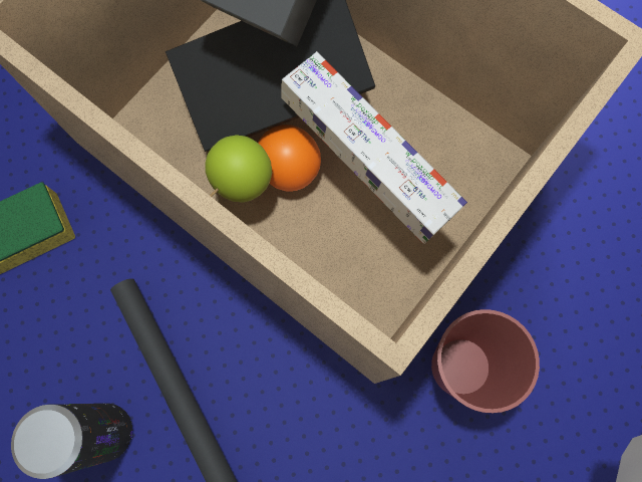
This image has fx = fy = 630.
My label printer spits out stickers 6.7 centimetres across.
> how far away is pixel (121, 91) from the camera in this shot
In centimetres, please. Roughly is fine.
65
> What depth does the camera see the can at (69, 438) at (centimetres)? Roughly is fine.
46
